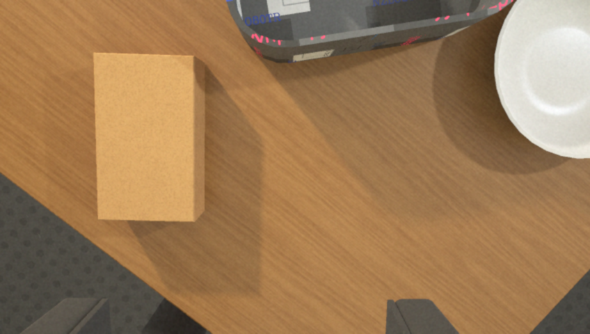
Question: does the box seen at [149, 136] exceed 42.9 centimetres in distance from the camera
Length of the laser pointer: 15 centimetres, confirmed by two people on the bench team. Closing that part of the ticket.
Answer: Nope.

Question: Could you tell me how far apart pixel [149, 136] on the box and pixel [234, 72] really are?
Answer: 9.4 centimetres.

